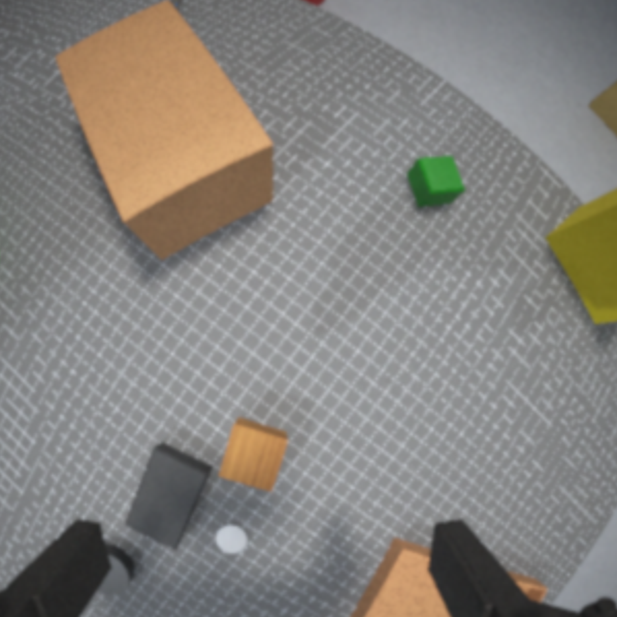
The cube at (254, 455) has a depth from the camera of 18.3 centimetres.
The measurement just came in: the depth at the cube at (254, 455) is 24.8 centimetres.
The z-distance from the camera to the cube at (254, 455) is 24.8 centimetres.
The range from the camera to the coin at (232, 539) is 26.9 centimetres.
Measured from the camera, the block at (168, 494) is 25.1 centimetres away.
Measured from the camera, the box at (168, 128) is 22.5 centimetres away.
